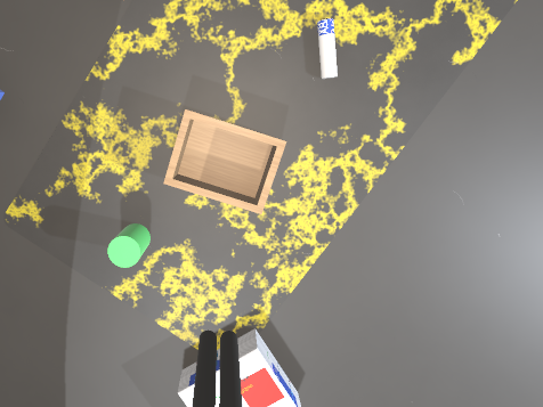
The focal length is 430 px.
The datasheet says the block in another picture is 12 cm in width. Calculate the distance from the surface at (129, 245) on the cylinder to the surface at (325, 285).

approx. 20.2 cm

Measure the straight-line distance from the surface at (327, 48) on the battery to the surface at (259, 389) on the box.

approx. 32.5 cm

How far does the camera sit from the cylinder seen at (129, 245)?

approx. 37.7 cm

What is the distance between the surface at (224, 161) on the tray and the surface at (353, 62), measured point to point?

approx. 15 cm

